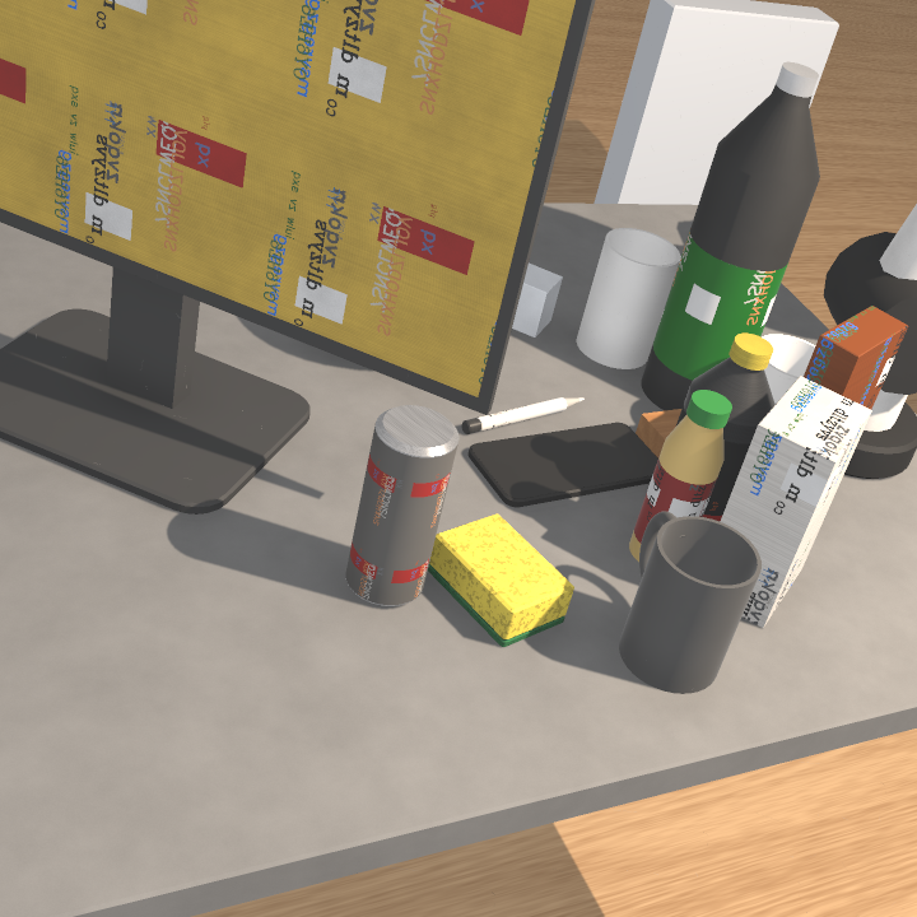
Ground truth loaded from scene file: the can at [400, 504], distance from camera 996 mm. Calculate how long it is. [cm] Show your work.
Distance ≈ 99.6 cm, as given
Edge pixels: (382, 606), (421, 407)
Apparent span = √((421 − 382)² + (606 − 407)²) = 203 px
Focal length ≈ 1370 px
Real span = distance × apparent span ÷ focal length = 99.6 × 203 ÷ 1370 = 14.8 cm
